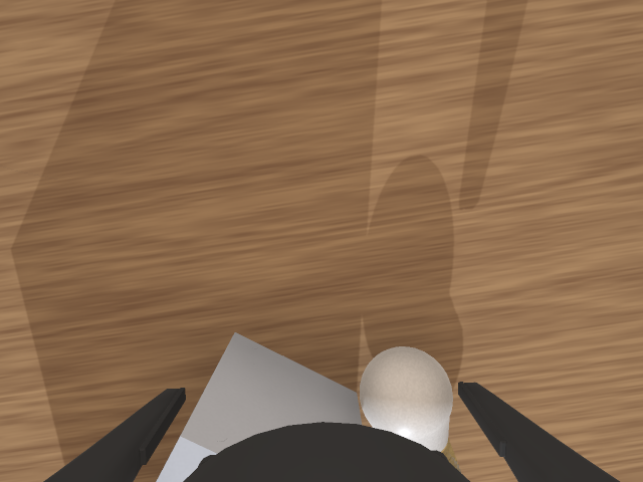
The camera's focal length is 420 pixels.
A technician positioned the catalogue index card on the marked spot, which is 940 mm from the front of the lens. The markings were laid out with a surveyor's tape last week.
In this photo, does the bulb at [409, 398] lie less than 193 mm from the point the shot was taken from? yes
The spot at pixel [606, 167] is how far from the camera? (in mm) 144 mm
